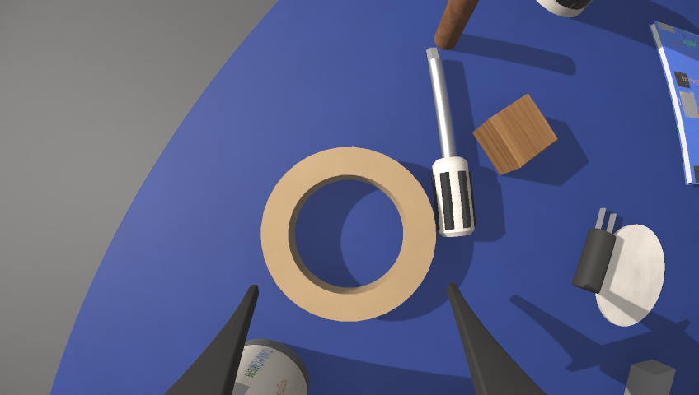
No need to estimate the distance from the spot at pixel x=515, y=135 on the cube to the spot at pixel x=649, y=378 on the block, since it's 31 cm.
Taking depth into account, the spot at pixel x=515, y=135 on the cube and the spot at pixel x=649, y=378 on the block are 31 cm apart.
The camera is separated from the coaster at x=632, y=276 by 29 cm.
